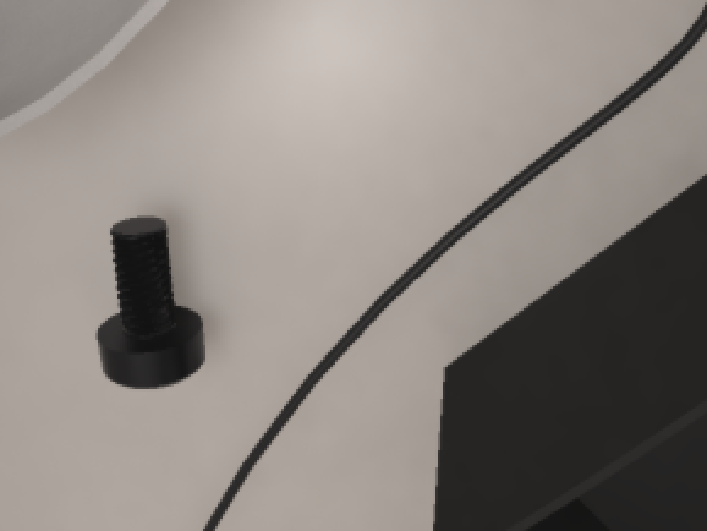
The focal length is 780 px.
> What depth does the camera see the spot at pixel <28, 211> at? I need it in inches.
8.8
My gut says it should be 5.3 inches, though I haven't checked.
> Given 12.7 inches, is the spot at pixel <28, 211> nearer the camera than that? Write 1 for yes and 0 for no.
1
